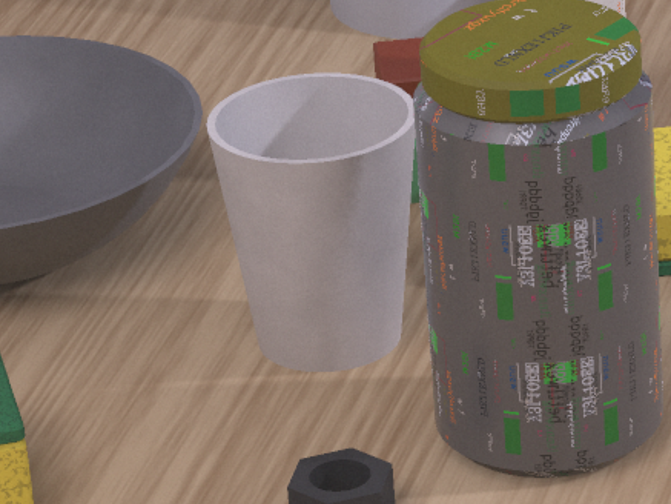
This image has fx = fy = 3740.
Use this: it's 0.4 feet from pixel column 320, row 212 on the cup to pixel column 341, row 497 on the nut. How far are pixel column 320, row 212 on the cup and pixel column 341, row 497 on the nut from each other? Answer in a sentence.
I get 0.4 feet.
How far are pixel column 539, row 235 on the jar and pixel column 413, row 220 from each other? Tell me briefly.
0.8 feet
